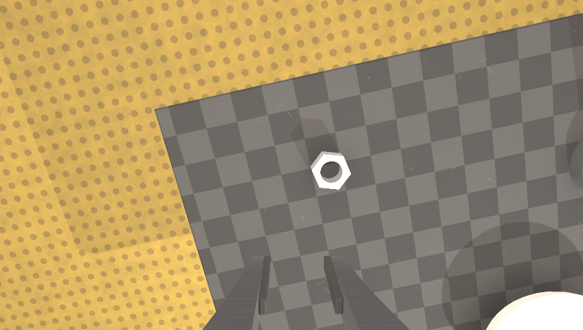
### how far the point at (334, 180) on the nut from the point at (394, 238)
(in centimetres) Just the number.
11.3

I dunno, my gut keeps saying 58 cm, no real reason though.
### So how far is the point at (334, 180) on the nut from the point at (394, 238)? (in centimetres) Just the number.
11.3

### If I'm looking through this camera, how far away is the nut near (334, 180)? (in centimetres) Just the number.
36.9

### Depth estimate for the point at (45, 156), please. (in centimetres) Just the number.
119.6

